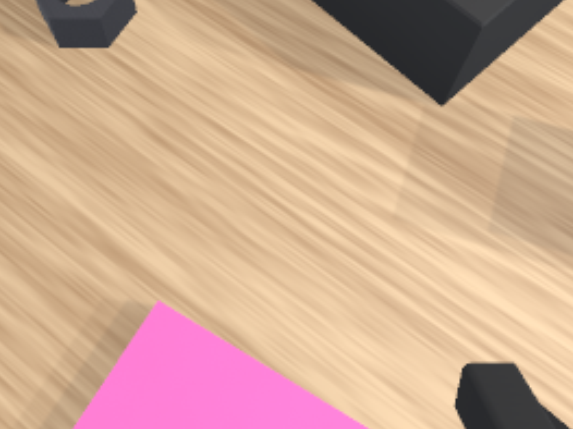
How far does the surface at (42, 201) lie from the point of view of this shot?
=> In camera coordinates, the surface at (42, 201) has a depth of 22.2cm.
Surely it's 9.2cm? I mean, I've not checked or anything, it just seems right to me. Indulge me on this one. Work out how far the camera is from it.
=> Seen from the camera, the surface at (42, 201) lies at a depth of 22.2cm.
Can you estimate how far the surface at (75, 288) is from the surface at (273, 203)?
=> Straight-line distance, the surface at (273, 203) to the surface at (75, 288): 7cm.
